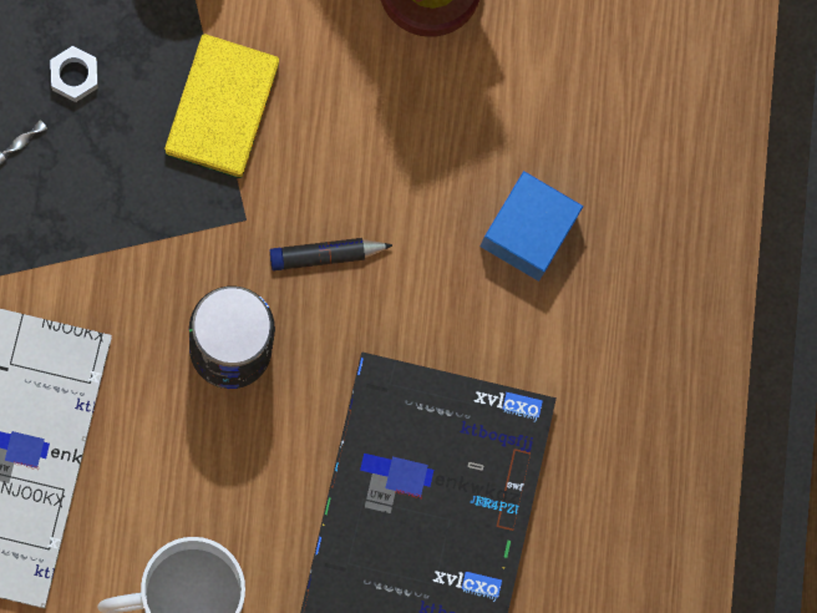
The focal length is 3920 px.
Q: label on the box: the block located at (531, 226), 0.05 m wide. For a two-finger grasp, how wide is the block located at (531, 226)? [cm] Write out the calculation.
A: Physical span: about 5.0 cm (from the question)
No estimate is needed, so the answer is 5.0 cm.
